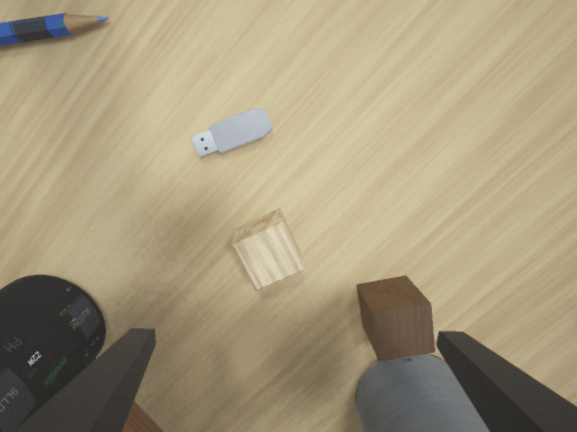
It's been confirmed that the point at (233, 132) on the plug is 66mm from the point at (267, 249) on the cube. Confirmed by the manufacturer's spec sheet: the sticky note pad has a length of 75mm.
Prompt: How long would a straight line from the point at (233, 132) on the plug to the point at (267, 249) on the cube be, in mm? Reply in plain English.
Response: A string stretched from the point at (233, 132) on the plug to the point at (267, 249) on the cube would measure 66mm.

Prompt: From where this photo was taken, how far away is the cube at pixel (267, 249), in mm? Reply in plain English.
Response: The distance from the camera to the cube at pixel (267, 249) is 168mm.

